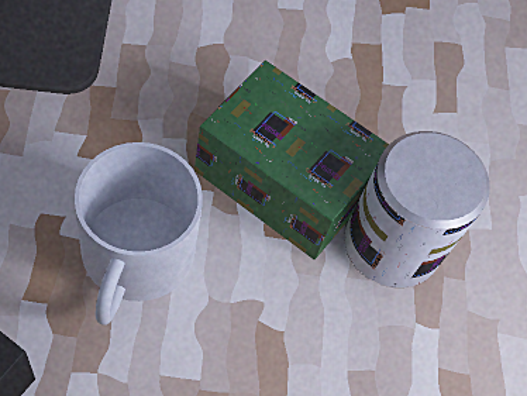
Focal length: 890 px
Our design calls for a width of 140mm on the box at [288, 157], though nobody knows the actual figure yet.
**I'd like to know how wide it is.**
123mm.

